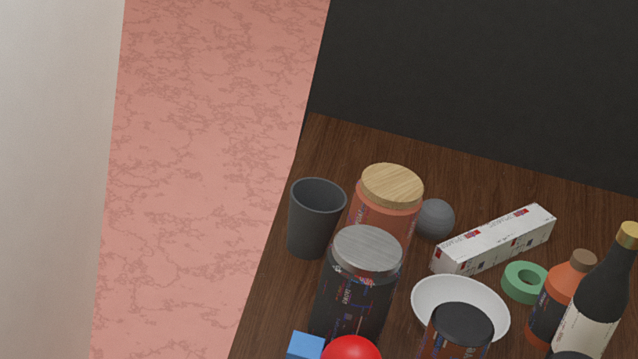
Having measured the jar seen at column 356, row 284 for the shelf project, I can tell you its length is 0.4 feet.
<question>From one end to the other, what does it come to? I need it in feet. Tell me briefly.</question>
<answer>From what you told me, 0.4 feet.</answer>
